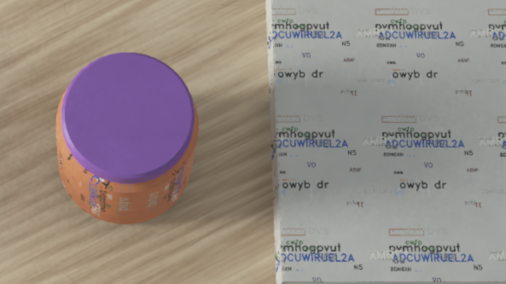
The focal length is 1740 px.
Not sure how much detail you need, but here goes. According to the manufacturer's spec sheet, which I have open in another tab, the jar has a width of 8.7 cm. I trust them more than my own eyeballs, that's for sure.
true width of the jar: 8.7 cm
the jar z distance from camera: 106.2 cm
